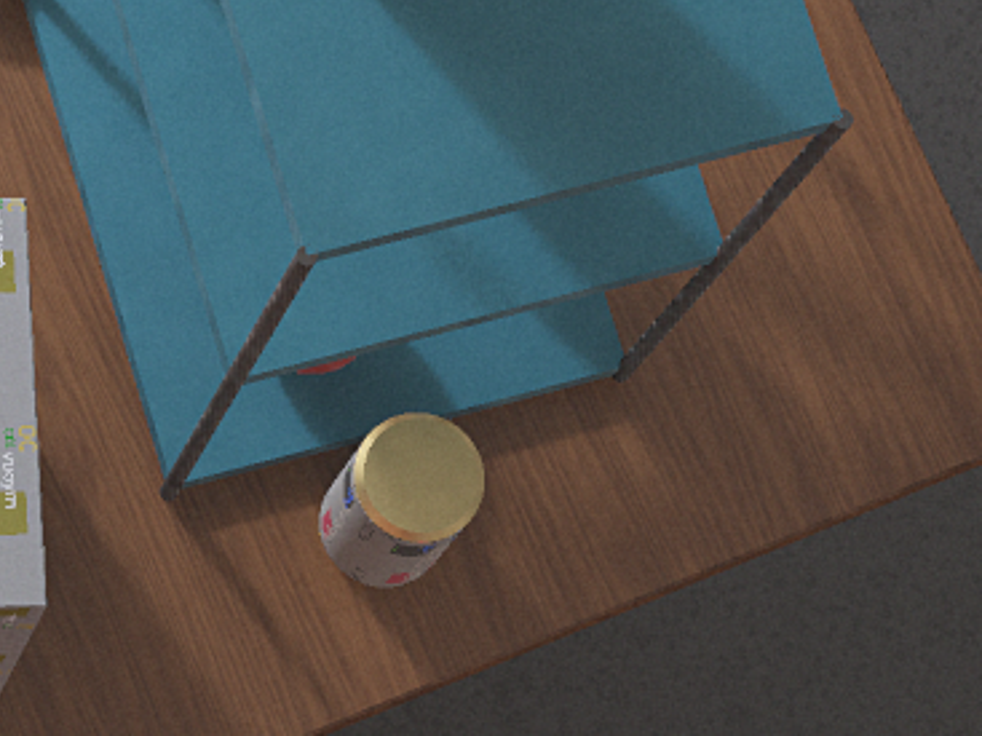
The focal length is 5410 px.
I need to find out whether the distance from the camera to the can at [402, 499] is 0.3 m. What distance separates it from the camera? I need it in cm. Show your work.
Actual size ≈ 6.4 cm
Opposite edges: (352, 458), (450, 542)
Size in pixels = √((450 − 352)² + (542 − 458)²) = 129 px
Distance from the camera = focal length × actual size ÷ size in pixels = 5410 × 6.4 ÷ 129 = 268.4 cm
